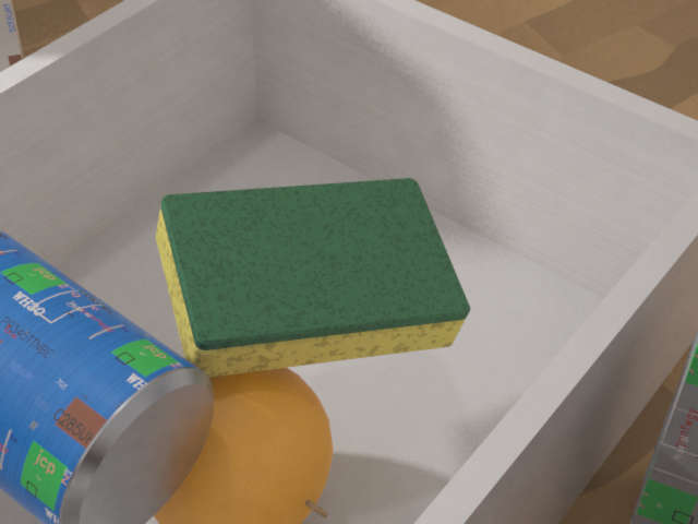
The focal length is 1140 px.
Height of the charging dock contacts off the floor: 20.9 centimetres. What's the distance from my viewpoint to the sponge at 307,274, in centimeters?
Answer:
approximately 45.6 centimetres
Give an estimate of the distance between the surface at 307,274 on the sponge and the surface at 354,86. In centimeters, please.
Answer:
approximately 19.8 centimetres
